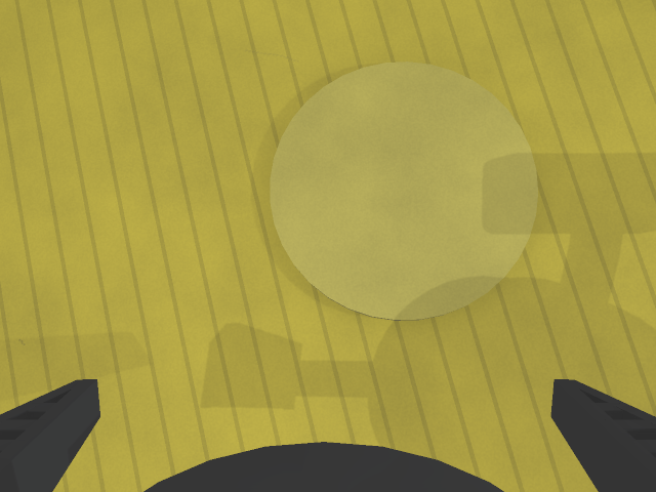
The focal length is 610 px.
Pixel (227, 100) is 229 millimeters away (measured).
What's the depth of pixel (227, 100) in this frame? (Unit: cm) 22.9 cm
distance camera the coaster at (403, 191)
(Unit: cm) 21.5 cm
